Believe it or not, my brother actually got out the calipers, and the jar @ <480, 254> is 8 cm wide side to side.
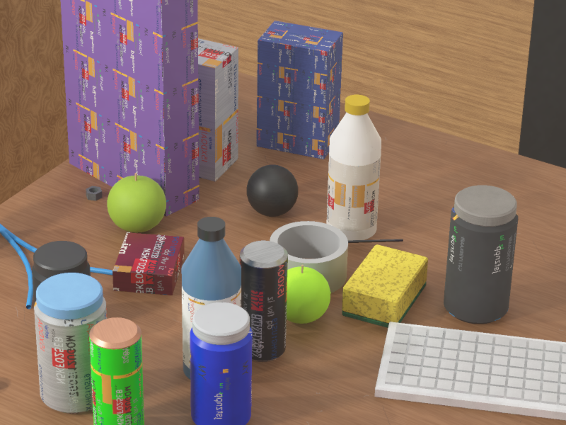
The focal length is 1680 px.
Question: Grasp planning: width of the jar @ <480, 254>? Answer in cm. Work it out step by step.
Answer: Real size ≈ 8.0 cm (given)
Answer: 8.0 cm
